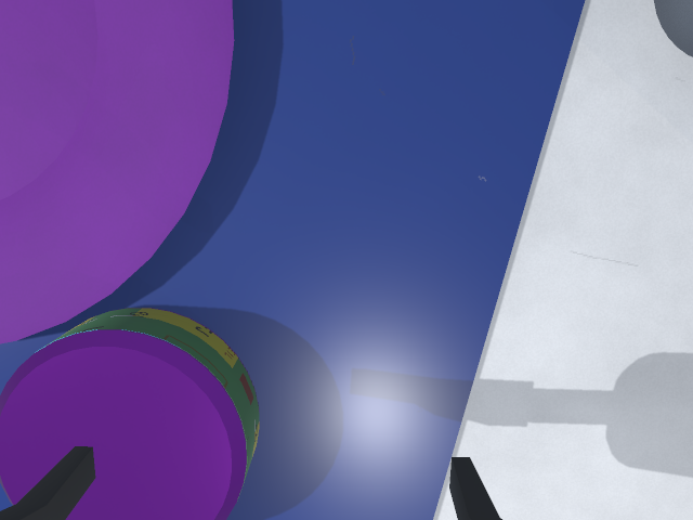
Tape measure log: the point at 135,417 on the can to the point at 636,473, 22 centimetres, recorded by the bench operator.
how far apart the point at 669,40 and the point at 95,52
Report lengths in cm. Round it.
23 centimetres
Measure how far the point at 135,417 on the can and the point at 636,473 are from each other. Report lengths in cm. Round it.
22 centimetres
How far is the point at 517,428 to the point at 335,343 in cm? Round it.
9 centimetres
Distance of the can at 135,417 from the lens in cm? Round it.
21 centimetres
